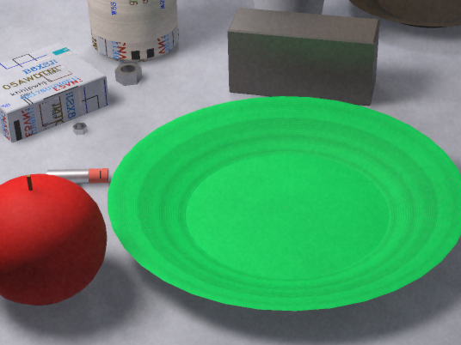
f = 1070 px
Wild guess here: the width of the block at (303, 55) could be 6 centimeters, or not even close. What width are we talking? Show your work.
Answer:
Distance: about 86.0 cm
Edges: (298, 96), (305, 13)
Apparent size = sqrt((305 - 298)^2 + (96 - 13)^2) = 83 px
True size = distance * apparent size / focal length = 86.0 * 83 / 1070 = 6.7 cm
